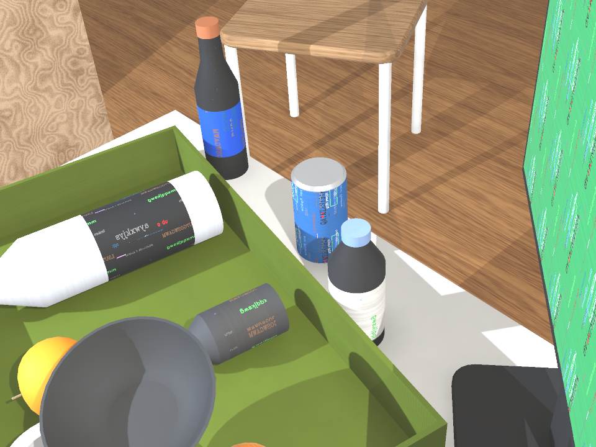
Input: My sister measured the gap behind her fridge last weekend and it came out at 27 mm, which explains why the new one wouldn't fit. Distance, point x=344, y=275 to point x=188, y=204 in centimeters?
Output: 25.4
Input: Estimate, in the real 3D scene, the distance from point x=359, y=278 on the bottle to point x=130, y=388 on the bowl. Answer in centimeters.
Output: 25
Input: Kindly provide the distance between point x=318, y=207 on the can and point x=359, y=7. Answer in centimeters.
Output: 111.3
